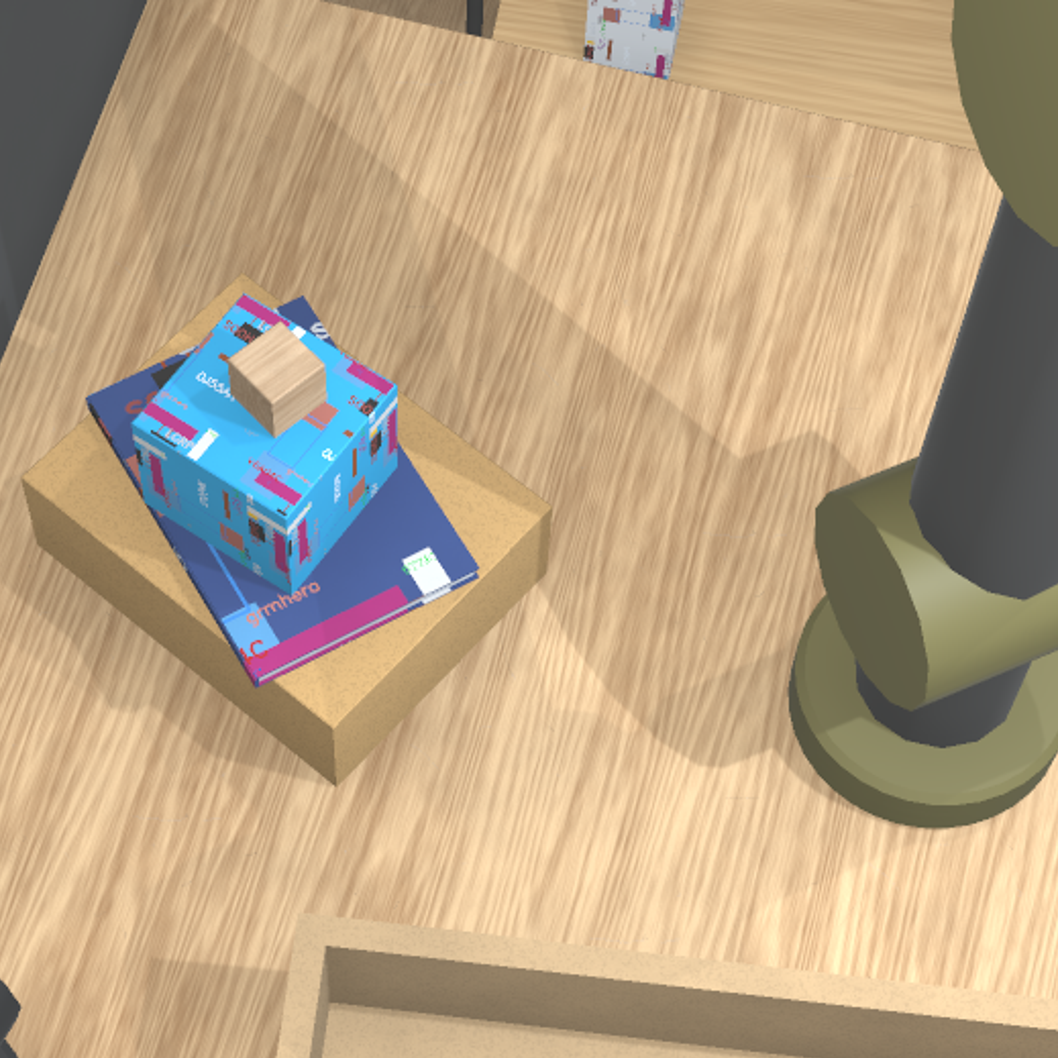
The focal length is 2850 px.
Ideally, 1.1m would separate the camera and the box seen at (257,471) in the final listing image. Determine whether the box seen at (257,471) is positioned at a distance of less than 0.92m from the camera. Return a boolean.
False
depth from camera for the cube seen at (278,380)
About 1.23m
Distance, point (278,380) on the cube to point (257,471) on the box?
About 0.04m
